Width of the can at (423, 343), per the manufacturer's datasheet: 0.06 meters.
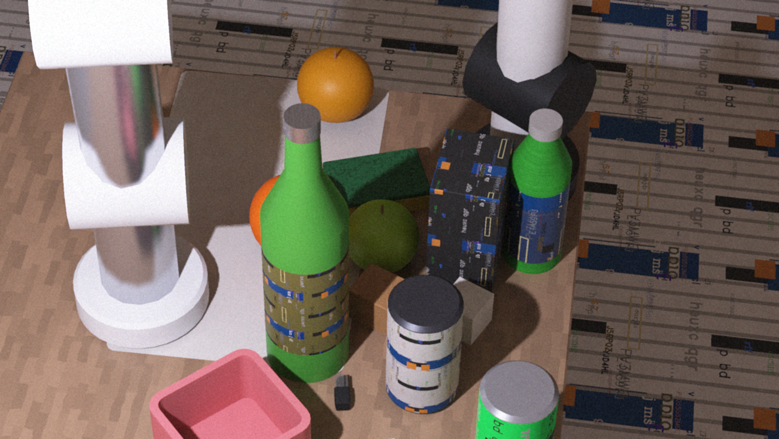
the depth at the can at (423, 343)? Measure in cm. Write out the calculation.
Real size ≈ 6.0 cm, as given
Opposite edges: (387, 343), (461, 345)
Size in the image = √((461 - 387)² + (345 - 343)²) = 74 px
Focal length ≈ 1880 px
Distance from the camera = focal length × real size / size in the image = 1880 × 6.0 / 74 = 152.4 cm
